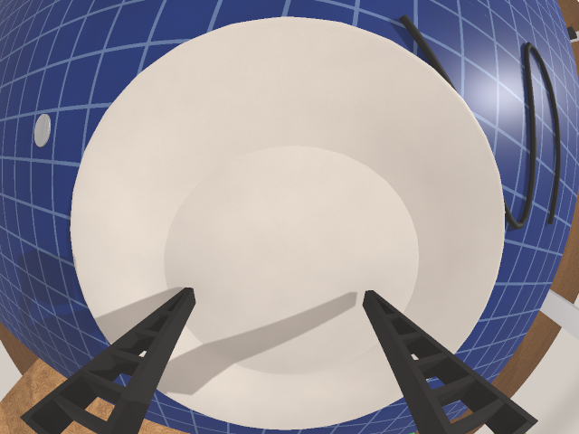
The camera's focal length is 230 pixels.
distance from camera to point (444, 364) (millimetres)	61
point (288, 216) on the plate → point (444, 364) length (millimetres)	92
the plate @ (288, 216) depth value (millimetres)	105
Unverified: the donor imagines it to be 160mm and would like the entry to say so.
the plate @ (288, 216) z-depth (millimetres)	105
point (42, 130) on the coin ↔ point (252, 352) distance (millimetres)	208
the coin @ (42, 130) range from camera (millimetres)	87
